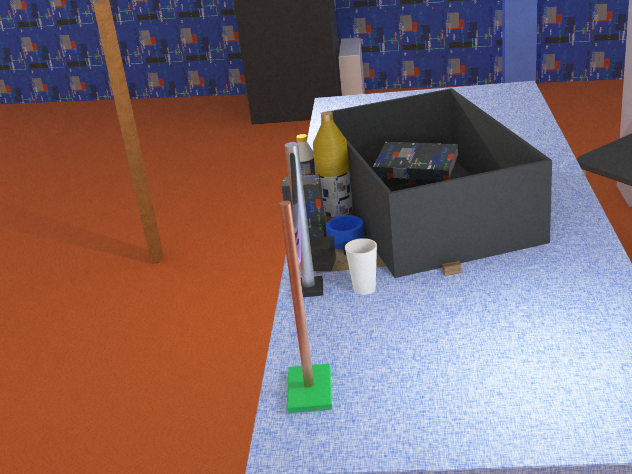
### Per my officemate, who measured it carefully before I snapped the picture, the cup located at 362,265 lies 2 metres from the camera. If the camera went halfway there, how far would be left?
1 metre.

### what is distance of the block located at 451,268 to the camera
Approx. 2.08 metres.

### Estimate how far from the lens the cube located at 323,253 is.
Approx. 2.14 metres.

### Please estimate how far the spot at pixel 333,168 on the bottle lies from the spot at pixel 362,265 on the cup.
Approx. 0.37 metres.

